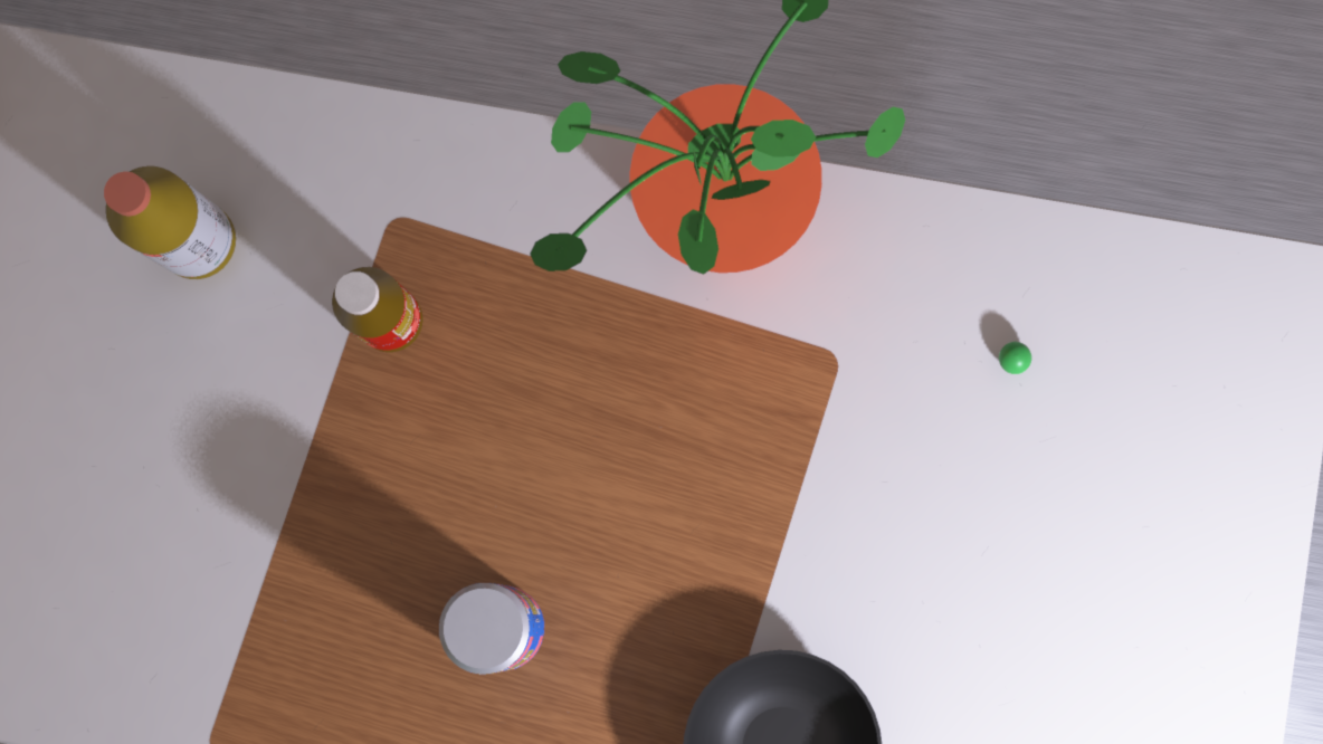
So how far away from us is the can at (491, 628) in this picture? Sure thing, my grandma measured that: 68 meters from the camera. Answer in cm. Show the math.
68 meters can't be right, so I'll go by the picture.
Actual size ≈ 8.1 cm
Opposite edges: (439, 628), (543, 628)
Apparent size = 543 − 439 = 104 px
Focal length ≈ 2230 px
Depth = focal length × actual size / apparent size = 2230 × 8.1 / 104 = 173.7 cm
